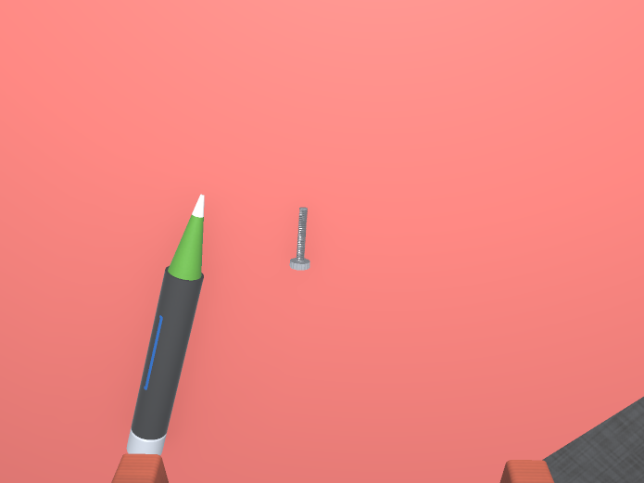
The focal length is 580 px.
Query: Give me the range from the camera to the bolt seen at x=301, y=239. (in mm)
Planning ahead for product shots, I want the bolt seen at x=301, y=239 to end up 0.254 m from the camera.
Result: That's 202 mm.
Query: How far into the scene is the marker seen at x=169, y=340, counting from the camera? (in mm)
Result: About 204 mm from the camera.
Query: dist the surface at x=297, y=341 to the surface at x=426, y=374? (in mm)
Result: About 51 mm, straight-line.
